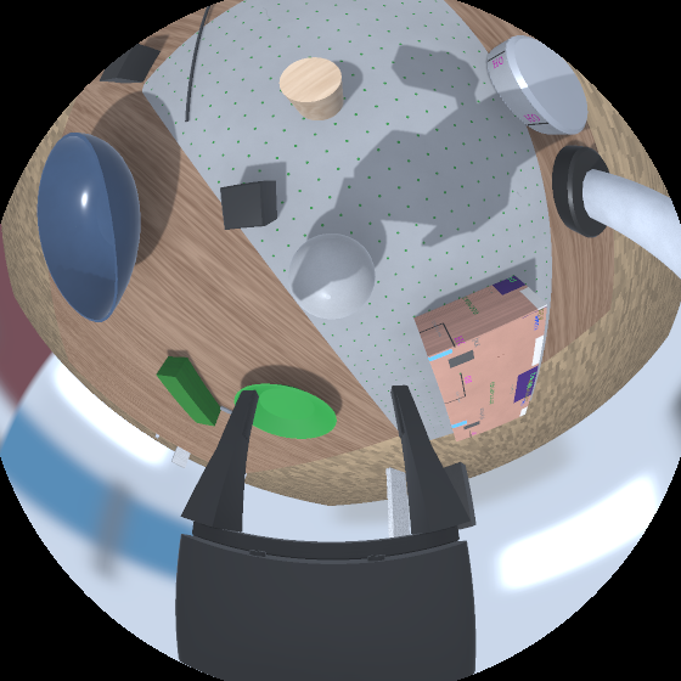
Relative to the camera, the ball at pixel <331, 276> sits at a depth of 12 cm.
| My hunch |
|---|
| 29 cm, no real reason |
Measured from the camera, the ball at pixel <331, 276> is 12 cm away.
